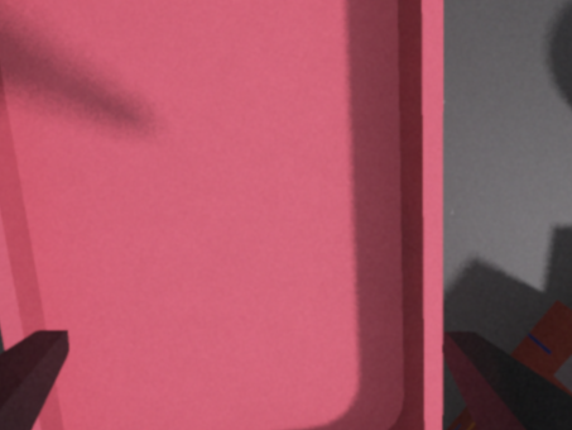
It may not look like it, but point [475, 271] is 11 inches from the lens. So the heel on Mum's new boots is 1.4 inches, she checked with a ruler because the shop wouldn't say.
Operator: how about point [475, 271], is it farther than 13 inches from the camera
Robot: Nope.
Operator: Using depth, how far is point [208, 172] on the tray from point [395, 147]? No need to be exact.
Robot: Approximately 3 inches.
